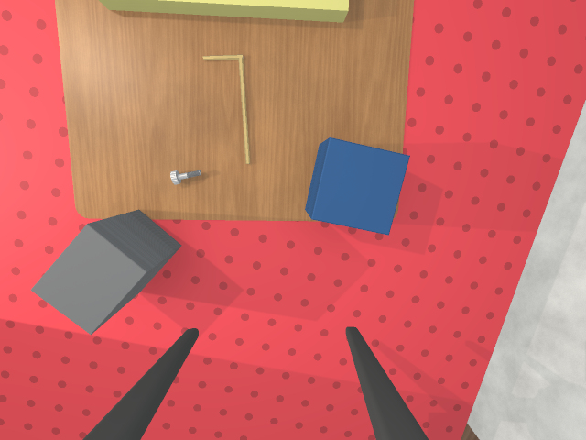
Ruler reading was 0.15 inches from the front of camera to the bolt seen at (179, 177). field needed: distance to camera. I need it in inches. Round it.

It looks closer to 8 inches, so I'd double-check that 0.15 inches.

